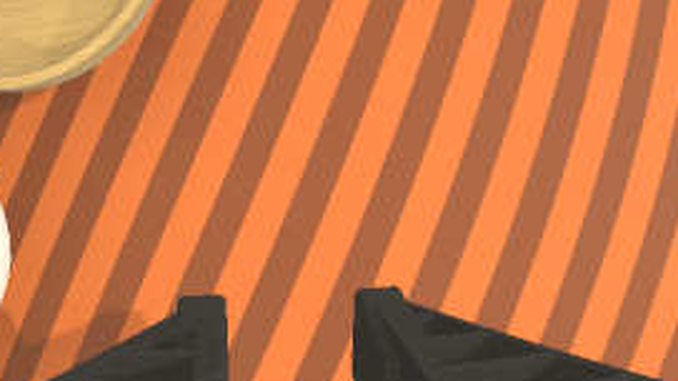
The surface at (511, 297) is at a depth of 18.8cm.
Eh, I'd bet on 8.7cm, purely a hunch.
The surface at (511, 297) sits 18.8cm from the camera.
